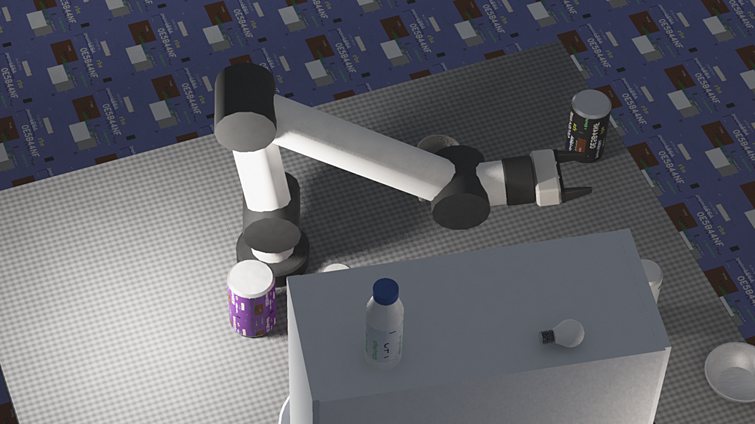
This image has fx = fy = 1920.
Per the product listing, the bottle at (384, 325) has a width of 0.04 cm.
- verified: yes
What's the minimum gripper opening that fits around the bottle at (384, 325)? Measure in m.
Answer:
It looks closer to 0.04 m, so I'd double-check that 0.04 cm.
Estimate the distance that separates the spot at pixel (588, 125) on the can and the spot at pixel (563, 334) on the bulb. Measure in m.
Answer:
0.93 m
